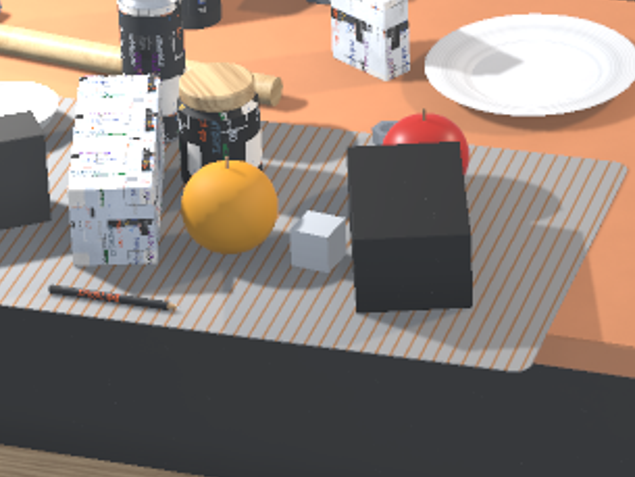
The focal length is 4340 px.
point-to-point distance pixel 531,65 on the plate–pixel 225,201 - 1.3ft
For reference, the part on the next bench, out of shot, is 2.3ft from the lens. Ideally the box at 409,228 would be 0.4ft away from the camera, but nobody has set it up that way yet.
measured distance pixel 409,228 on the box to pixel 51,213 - 1.1ft
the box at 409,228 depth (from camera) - 11ft
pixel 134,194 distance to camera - 11.3ft
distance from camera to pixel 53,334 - 14.6ft
